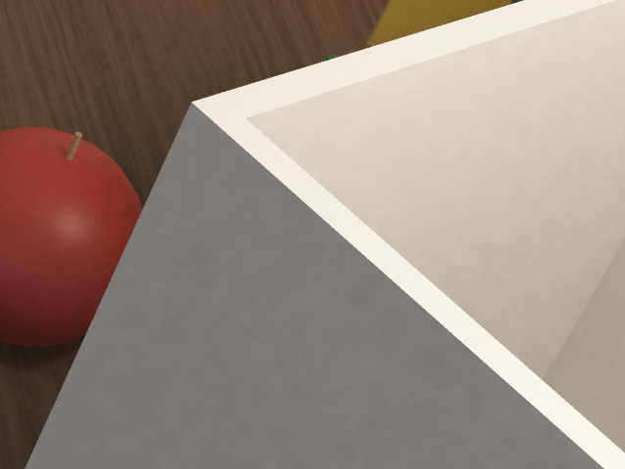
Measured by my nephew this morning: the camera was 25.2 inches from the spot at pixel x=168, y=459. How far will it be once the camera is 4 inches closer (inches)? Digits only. 21.2
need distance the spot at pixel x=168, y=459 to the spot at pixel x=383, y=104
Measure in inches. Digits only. 3.8
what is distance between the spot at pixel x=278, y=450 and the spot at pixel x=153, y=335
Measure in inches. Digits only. 1.6
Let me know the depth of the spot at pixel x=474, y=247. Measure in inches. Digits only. 30.1
